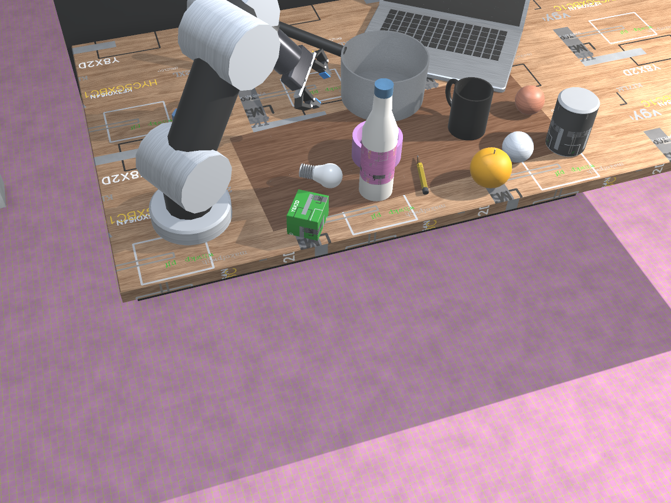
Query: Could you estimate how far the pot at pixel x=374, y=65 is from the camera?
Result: 1.62 m
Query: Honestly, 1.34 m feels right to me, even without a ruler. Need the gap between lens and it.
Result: 1.62 m
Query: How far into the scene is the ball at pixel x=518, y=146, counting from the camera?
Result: 1.42 m
